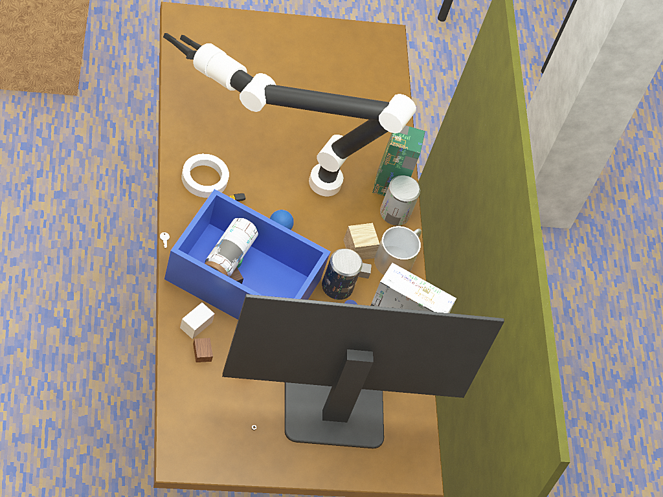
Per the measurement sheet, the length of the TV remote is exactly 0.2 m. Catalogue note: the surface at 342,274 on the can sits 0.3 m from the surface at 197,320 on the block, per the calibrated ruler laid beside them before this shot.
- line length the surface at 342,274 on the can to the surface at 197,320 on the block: 0.3 m
